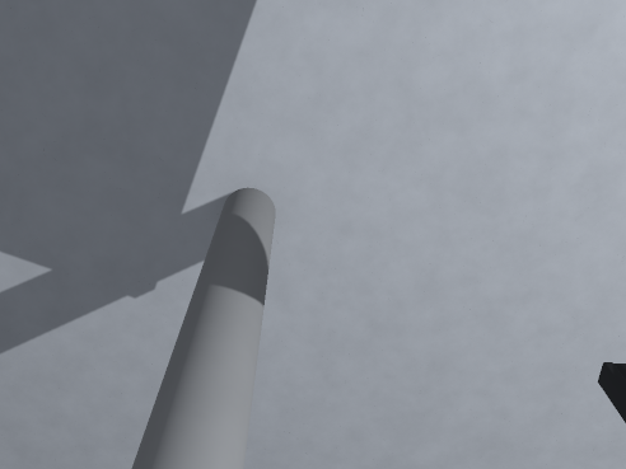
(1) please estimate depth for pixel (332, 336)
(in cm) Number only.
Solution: 113.8
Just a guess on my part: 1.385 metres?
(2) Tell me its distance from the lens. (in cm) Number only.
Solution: 113.8
